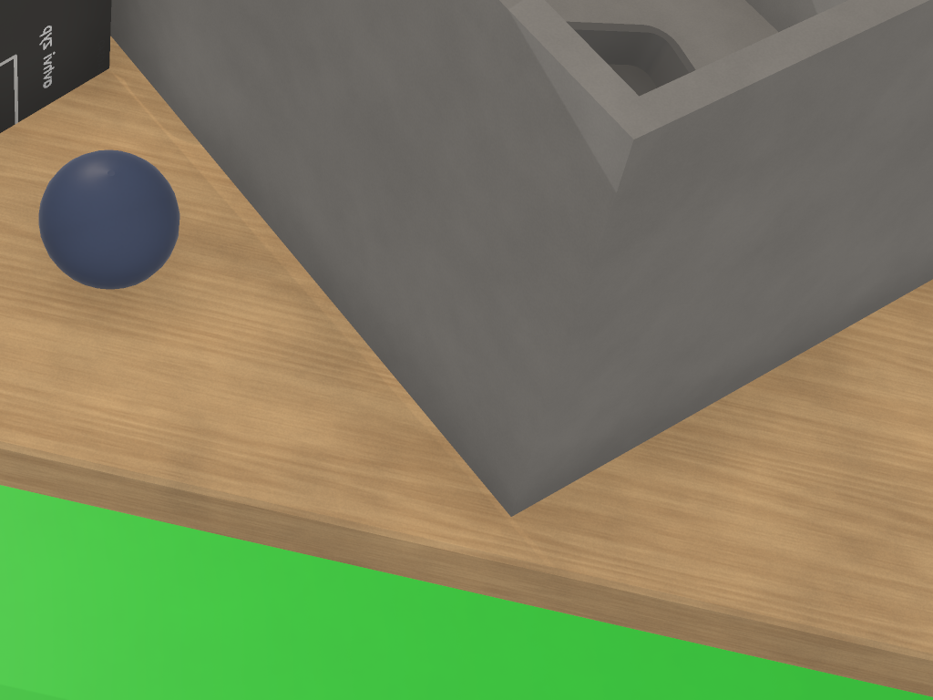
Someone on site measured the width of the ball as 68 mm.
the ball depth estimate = 1002 mm.
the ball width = 68 mm.
